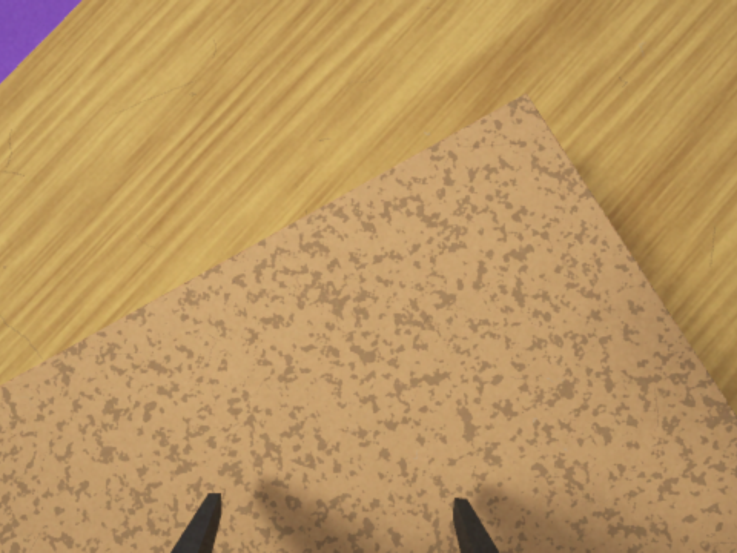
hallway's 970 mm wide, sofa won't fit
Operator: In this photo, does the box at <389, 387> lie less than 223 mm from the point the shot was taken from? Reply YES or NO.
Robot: YES
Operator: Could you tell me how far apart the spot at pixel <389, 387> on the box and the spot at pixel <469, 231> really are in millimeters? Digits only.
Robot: 52
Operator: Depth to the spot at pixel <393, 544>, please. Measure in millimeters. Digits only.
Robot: 147
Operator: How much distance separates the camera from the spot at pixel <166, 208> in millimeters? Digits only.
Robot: 227
